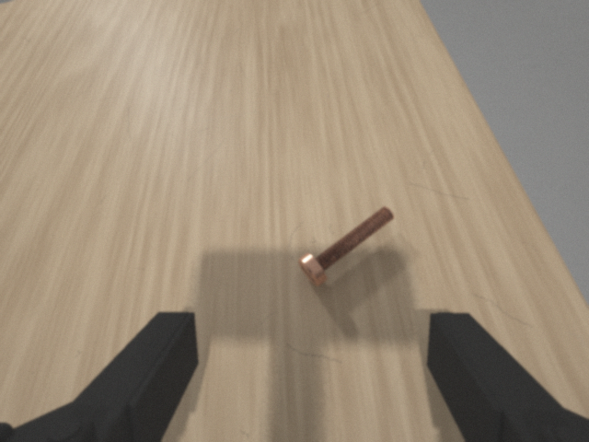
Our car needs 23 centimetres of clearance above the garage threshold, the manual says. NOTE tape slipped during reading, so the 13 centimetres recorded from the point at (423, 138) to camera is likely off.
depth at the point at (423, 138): 16.3 centimetres.
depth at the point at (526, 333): 11.2 centimetres.
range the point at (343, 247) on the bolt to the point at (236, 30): 18 centimetres.
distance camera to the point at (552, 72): 109.7 centimetres.
